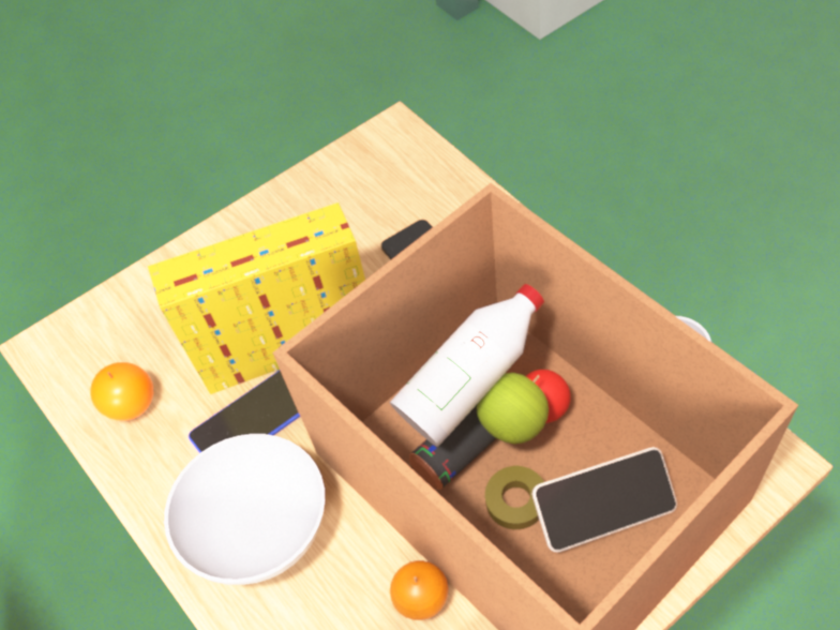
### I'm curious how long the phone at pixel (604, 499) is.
Roughly 15.3 cm

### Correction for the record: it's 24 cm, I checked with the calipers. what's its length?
24 cm

